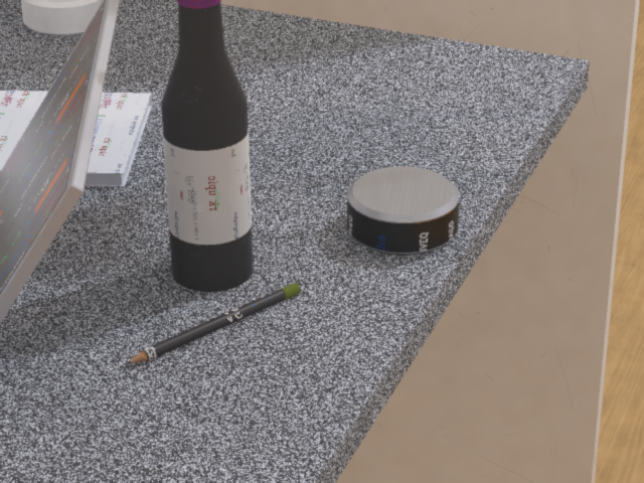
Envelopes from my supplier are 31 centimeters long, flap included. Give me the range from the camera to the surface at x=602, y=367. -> around 189.1 centimeters
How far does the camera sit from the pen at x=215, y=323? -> around 116.6 centimeters
